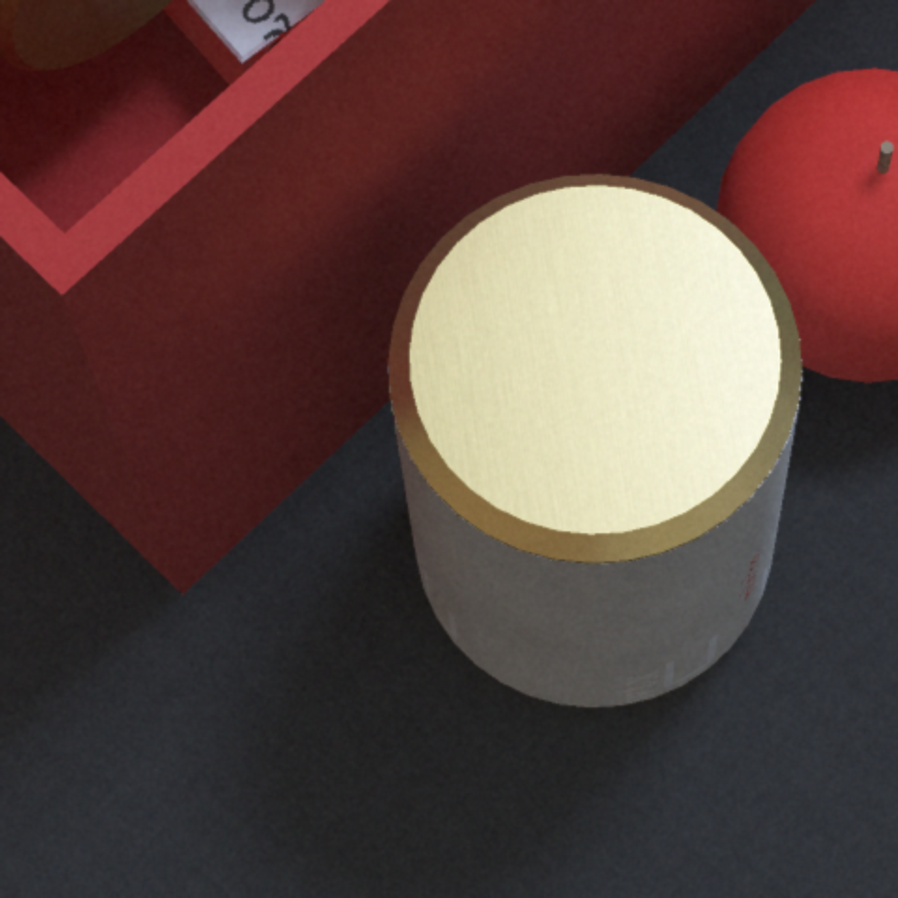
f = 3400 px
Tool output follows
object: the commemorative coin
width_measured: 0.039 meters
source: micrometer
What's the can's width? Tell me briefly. 0.071 meters
